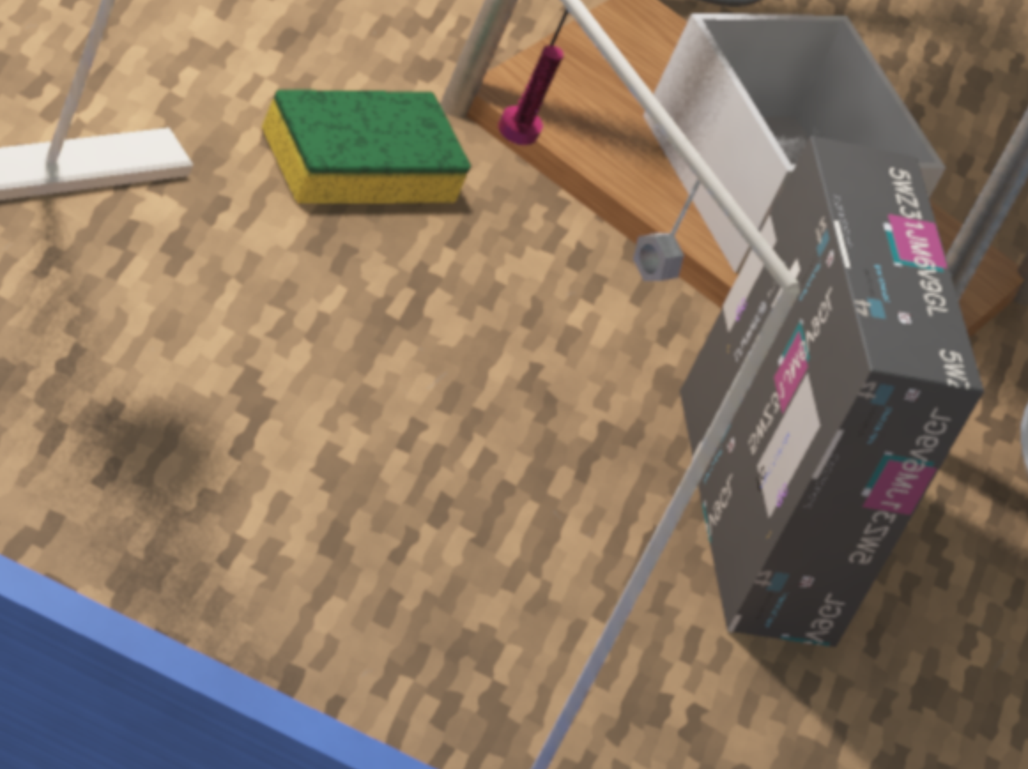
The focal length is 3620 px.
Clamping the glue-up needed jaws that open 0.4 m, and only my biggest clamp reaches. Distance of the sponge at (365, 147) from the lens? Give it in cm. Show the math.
Physical size: about 10.7 cm
Endpoints: (271, 145), (460, 145)
Size in the image = 460 - 271 = 189 px
Depth = focal length * physical size / size in the image = 3620 * 10.7 / 189 = 204.9 cm
